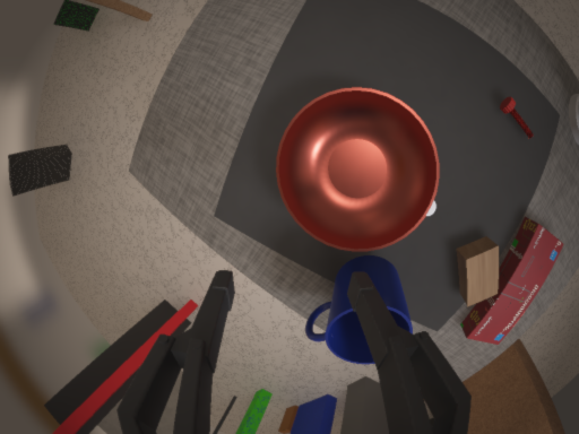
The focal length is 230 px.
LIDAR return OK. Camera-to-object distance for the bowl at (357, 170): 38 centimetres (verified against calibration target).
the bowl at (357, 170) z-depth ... 38 centimetres
